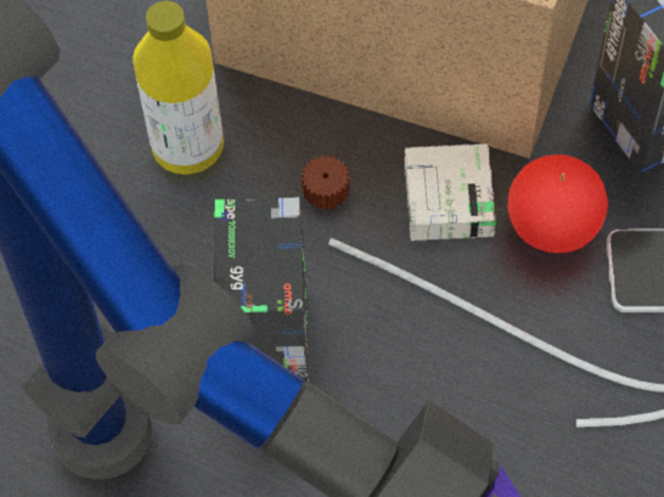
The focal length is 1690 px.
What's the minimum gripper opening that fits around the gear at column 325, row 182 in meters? 0.04 m
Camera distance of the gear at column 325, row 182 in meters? 1.45 m
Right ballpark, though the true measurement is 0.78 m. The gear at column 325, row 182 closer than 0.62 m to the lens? No
